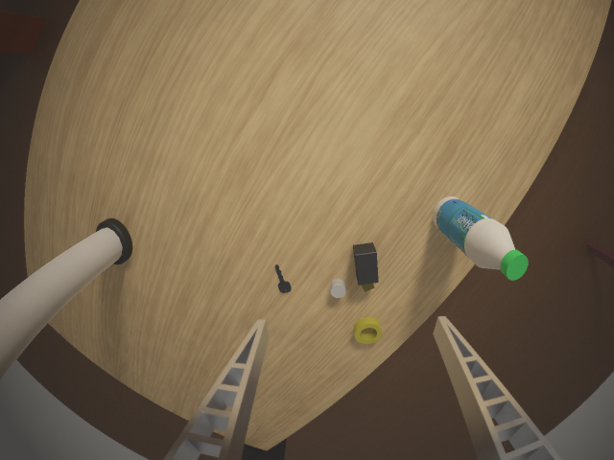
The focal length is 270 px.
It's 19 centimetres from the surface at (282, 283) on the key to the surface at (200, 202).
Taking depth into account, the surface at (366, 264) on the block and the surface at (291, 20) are 37.7 centimetres apart.
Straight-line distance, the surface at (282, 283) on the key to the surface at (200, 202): 19 centimetres.
